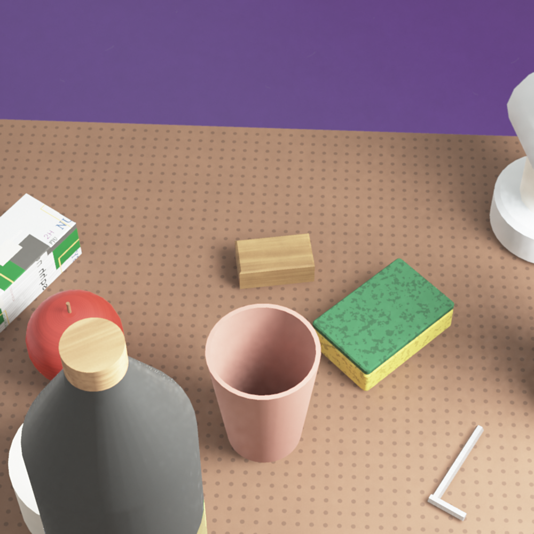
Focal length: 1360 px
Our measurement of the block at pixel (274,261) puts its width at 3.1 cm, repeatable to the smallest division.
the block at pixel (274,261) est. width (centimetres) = 3.1
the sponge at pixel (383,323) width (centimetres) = 5.4
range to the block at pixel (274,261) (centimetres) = 87
